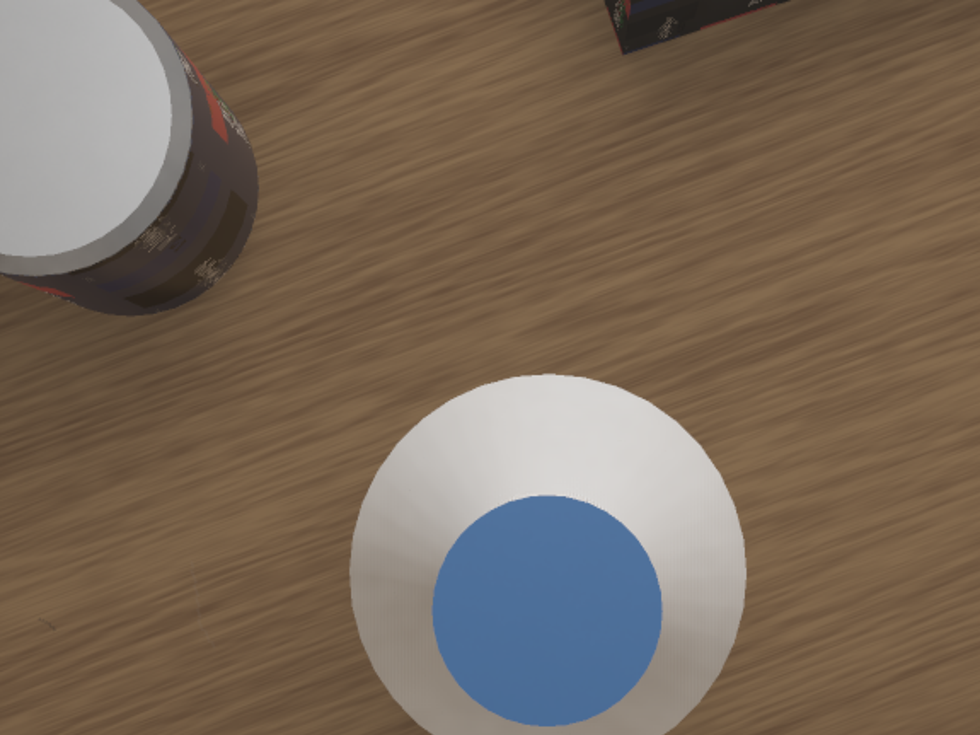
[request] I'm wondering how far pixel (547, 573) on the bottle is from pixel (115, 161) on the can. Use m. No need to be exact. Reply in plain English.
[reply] roughly 0.23 m
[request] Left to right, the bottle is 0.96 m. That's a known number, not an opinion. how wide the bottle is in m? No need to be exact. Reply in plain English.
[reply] That 0.96 m doesn't fit this picture. I'd estimate 0.07 m.
